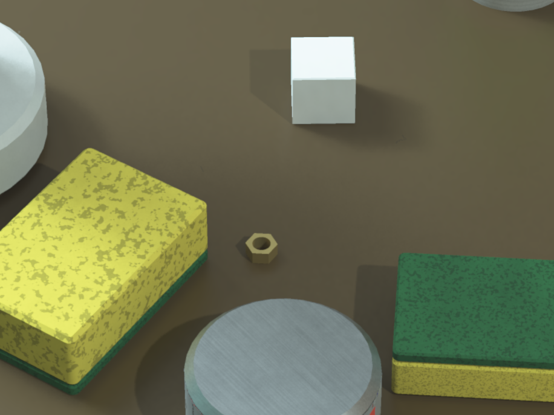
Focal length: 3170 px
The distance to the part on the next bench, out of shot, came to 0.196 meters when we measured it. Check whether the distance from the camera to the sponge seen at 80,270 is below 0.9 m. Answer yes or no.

No.

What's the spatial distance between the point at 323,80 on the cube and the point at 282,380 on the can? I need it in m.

0.2 m.

